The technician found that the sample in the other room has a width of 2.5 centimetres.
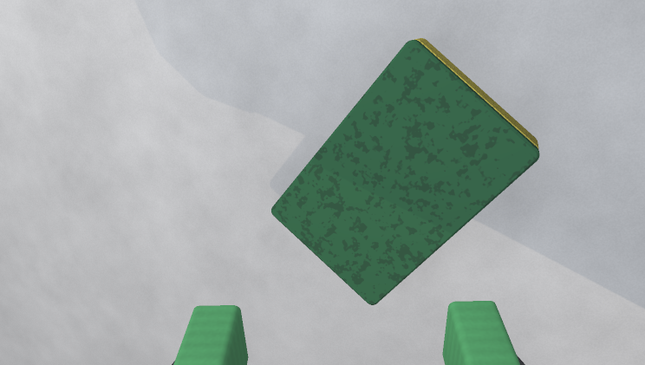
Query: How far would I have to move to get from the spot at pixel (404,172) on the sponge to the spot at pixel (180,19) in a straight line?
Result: Roughly 14.7 centimetres
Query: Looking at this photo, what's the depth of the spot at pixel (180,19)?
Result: Roughly 26.5 centimetres
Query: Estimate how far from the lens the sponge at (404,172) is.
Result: Roughly 21.9 centimetres
